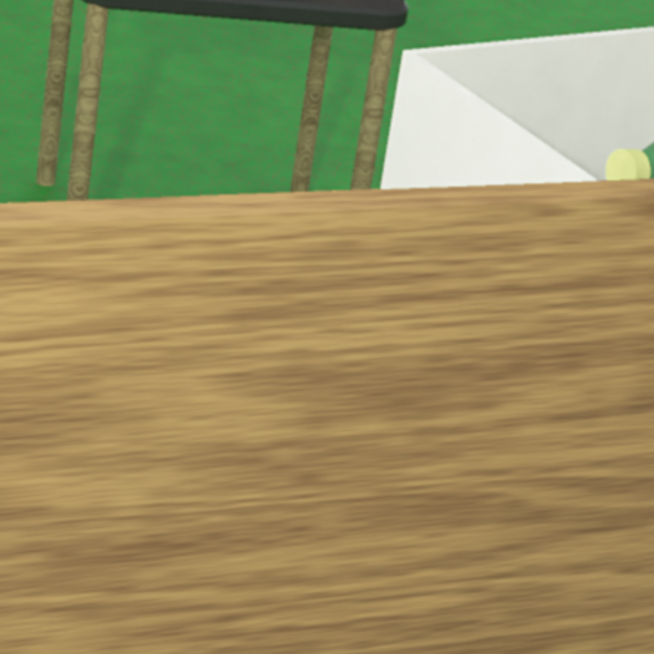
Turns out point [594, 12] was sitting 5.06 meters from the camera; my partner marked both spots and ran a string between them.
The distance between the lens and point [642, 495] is 1.33 meters.
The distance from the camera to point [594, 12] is 5.06 meters.
